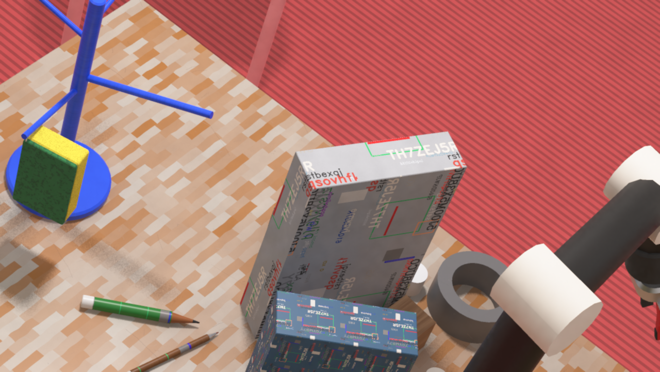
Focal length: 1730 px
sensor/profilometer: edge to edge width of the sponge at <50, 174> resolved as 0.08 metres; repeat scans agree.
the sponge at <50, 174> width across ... 0.08 metres
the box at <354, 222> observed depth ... 2.02 metres
